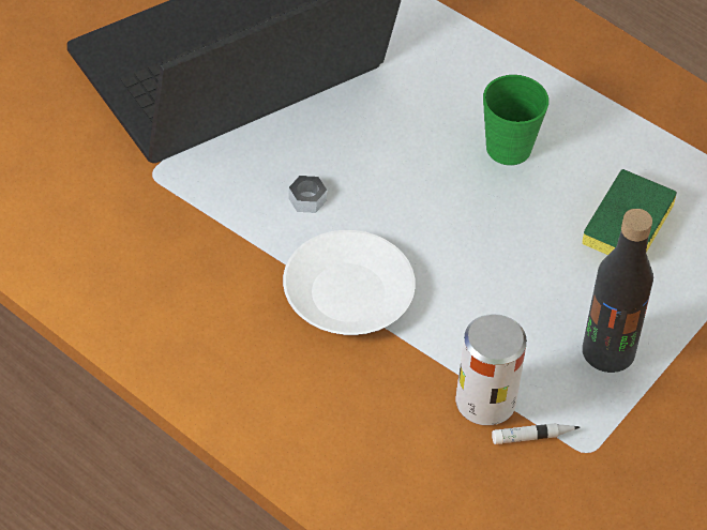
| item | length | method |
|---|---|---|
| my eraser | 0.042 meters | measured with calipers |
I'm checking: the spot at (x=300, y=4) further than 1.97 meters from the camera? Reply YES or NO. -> YES.
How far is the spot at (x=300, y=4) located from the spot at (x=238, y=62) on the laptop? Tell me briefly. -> About 0.28 meters.
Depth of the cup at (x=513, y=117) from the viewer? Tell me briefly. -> It's about 2.71 meters away.
